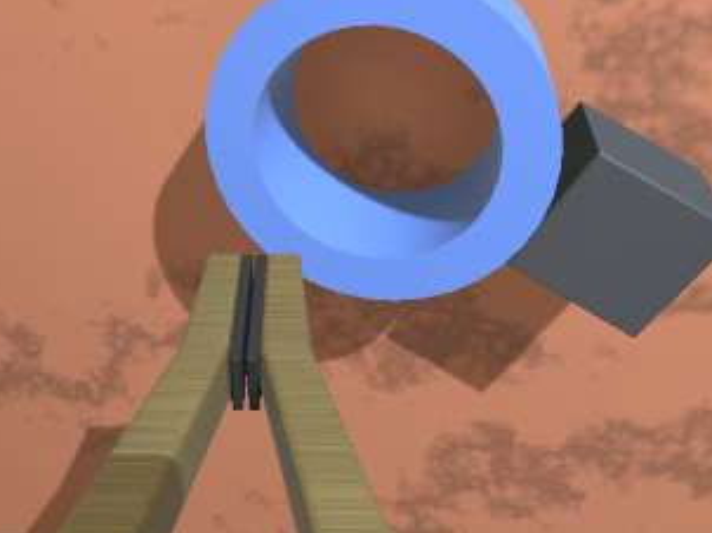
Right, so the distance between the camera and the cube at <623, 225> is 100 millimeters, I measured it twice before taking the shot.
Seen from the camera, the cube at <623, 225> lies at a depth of 100 millimeters.
